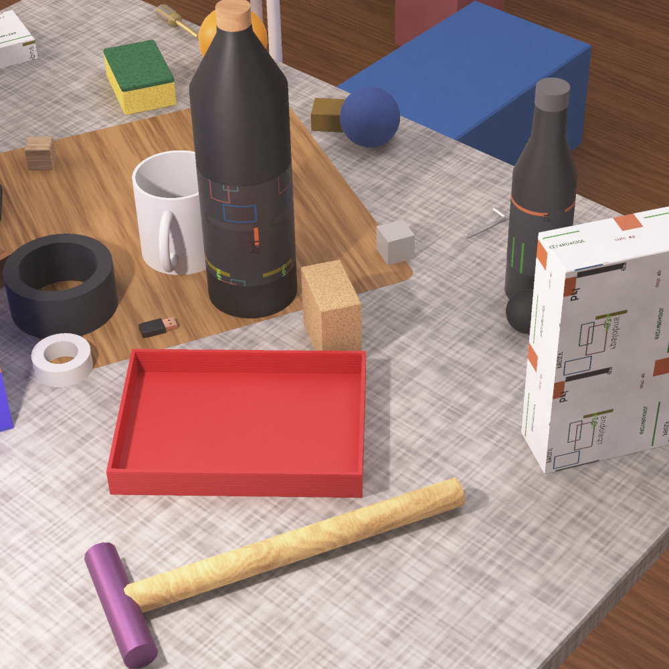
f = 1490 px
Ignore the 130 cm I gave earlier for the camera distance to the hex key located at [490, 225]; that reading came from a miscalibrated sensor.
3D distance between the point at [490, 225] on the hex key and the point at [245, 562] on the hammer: 52 cm.
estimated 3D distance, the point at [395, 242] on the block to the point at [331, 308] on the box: 17 cm.
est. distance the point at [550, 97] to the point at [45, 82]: 72 cm.
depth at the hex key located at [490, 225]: 154 cm.
